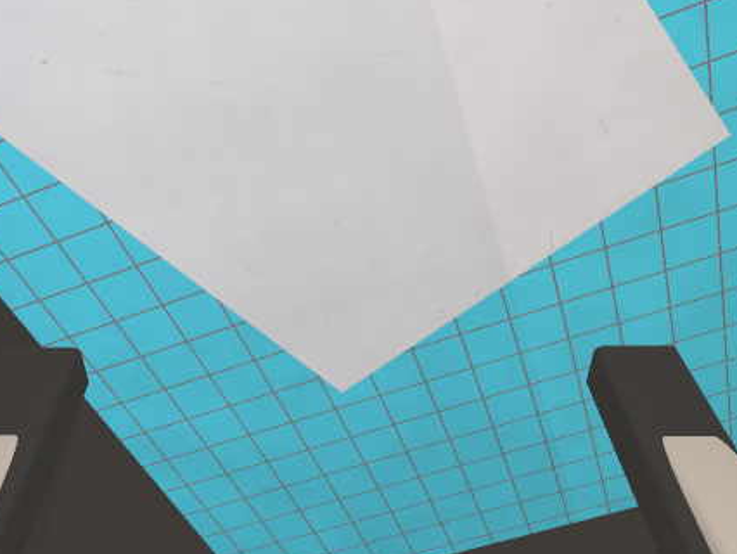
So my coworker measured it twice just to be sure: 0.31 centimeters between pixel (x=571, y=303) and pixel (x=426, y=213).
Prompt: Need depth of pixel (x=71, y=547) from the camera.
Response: 182.9 centimeters.

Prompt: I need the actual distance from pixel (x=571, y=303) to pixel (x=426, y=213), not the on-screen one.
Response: Roughly 12.8 centimeters. The 0.31 centimeters figure must have the wrong number or unit.

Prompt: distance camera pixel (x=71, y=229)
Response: 40.7 centimeters.

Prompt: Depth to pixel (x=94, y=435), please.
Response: 158.2 centimeters.

